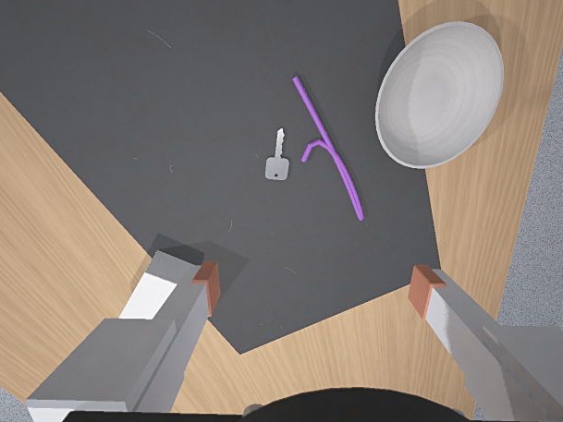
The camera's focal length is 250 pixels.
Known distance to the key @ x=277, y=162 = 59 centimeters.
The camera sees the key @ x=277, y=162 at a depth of 59 centimeters.
